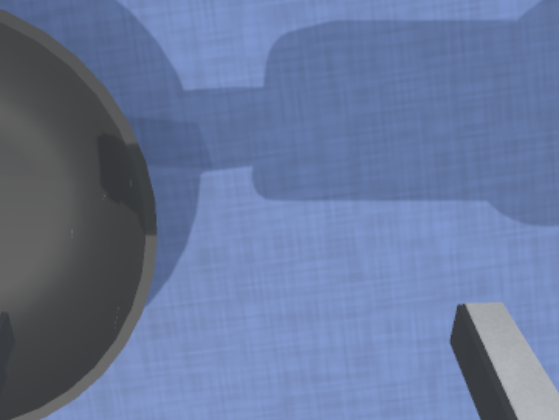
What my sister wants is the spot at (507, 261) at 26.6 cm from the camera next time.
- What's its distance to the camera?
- The spot at (507, 261) sits about 20.6 cm away.
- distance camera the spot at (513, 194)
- Roughly 20.3 cm from the viewpoint.
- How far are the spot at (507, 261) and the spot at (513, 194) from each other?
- About 2 cm, straight-line.
